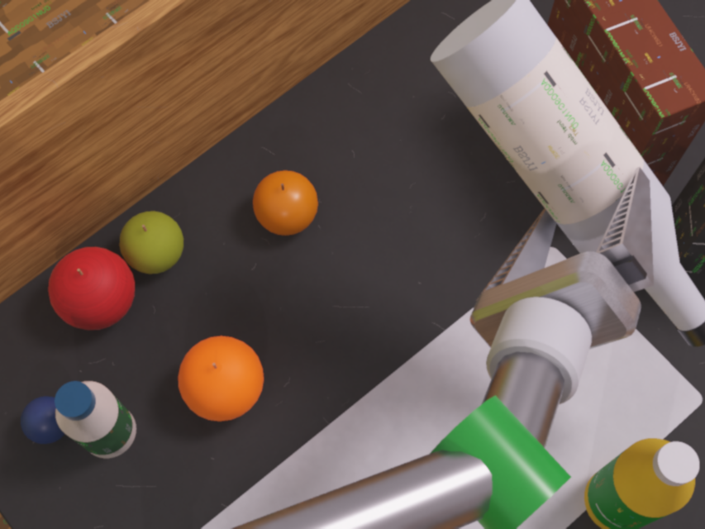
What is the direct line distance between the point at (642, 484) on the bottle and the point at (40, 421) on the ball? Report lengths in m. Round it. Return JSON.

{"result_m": 0.51}

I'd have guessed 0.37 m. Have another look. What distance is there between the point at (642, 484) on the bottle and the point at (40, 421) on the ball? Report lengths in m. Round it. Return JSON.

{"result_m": 0.51}

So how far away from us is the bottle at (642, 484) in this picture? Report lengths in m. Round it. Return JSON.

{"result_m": 0.71}

